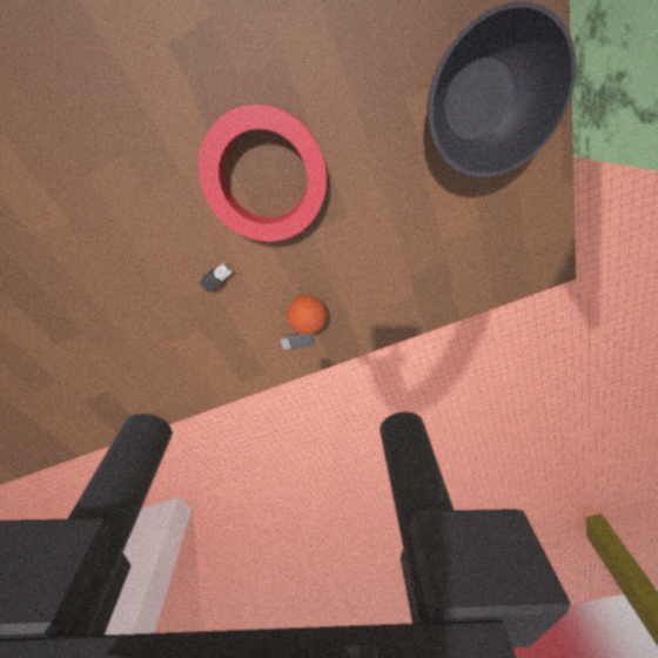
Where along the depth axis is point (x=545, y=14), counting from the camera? 230 millimeters
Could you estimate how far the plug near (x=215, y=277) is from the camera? 353 millimeters
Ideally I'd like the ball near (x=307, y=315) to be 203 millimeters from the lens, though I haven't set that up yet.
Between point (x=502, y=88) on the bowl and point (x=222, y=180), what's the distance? 248 millimeters
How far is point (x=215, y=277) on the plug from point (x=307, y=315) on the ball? 102 millimeters
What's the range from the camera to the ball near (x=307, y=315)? 350 millimeters
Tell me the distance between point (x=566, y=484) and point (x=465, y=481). 671 millimeters
